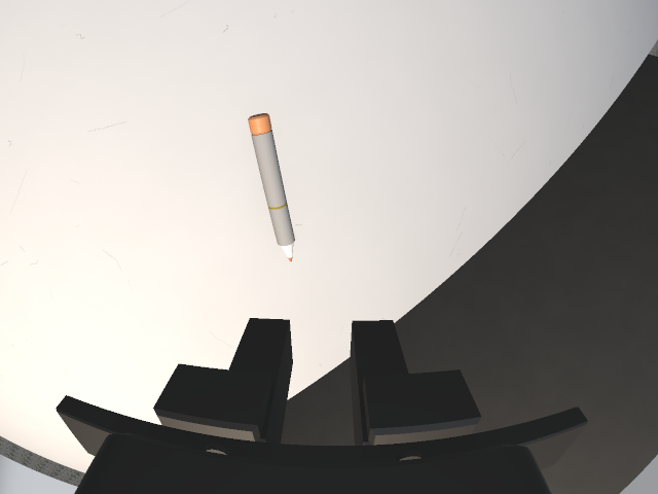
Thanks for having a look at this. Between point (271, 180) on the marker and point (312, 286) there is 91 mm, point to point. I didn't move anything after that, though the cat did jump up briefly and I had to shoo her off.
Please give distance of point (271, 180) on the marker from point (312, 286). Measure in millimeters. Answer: 91 mm
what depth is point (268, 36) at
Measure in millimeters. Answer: 128 mm
